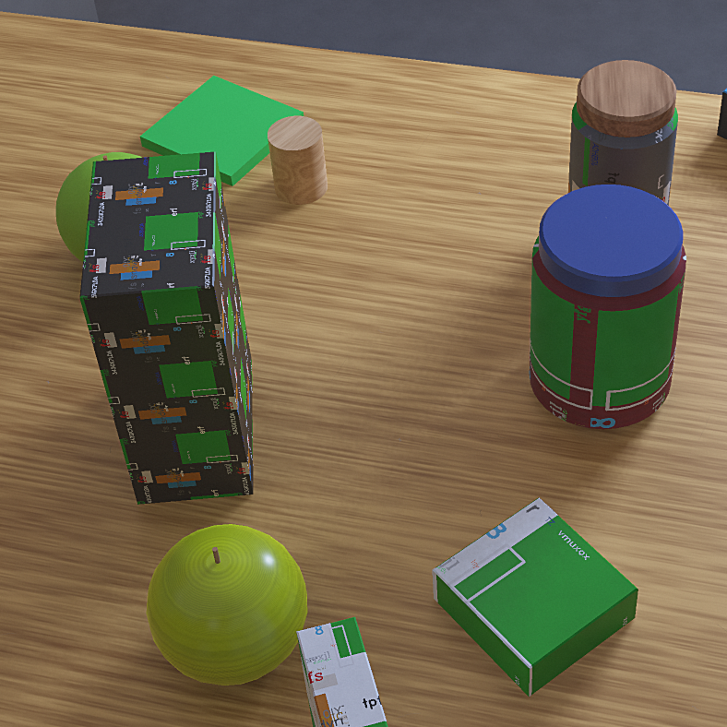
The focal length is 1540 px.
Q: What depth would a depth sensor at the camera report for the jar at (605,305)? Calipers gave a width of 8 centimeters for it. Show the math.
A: True size ≈ 8.0 cm (given)
Edge pixels: (530, 304), (680, 308)
Size in pixels = √((680 − 530)² + (308 − 304)²) = 150 px
Depth = focal length × true size / size in pixels = 1540 × 8.0 / 150 = 82.1 cm
